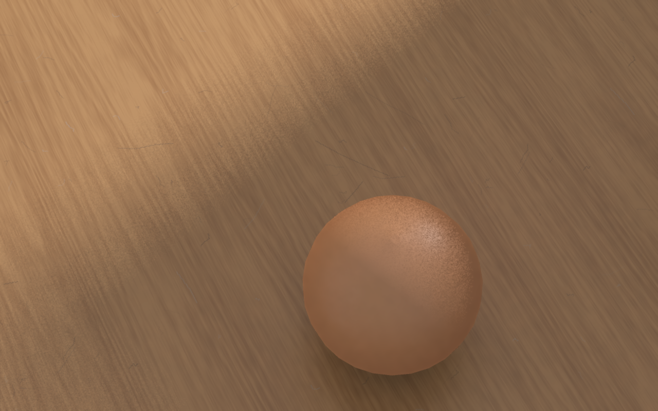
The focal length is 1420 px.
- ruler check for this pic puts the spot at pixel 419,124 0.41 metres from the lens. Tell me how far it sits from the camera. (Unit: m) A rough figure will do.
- 0.41 metres
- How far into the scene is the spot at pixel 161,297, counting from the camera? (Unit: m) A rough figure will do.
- ~0.38 metres
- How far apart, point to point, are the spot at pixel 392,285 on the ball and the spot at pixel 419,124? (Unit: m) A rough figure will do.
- ~0.09 metres
